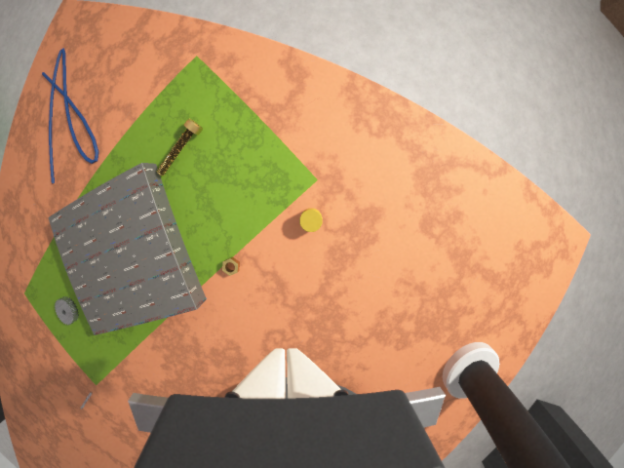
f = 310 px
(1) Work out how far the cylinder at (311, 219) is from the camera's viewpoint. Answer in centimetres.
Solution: 33.8 centimeters
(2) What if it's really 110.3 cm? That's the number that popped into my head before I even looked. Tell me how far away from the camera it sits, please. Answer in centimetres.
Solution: 33.8 centimeters
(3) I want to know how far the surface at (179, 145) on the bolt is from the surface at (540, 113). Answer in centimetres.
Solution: 156.2 centimeters
